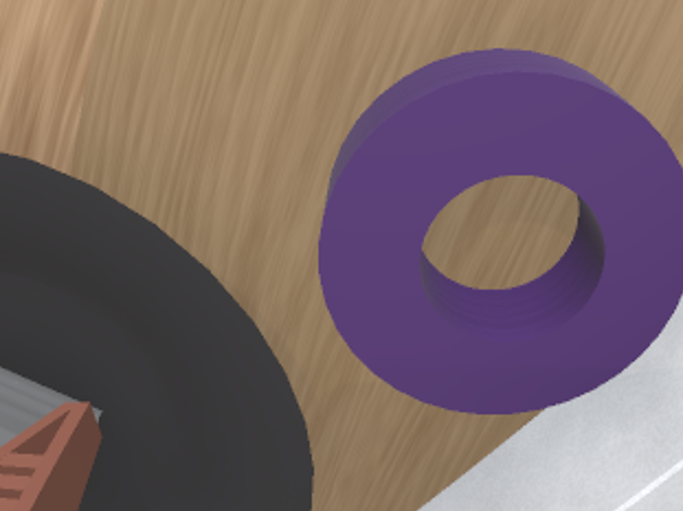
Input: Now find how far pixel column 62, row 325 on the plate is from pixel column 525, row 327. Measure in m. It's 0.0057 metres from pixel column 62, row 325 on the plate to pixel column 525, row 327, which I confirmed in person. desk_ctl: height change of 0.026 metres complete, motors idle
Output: About 0.095 metres, going by the photo. Is 0.0057 metres a typo?
